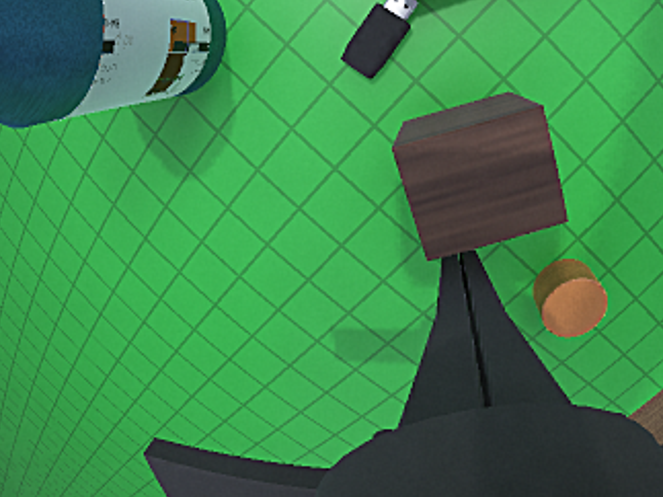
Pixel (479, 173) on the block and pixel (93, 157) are 190 millimeters apart.
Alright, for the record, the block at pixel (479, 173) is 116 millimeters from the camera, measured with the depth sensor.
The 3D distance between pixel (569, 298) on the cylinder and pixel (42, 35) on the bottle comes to 197 millimeters.
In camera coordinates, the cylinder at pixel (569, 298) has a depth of 163 millimeters.
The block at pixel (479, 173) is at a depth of 116 millimeters.
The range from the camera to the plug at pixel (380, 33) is 147 millimeters.
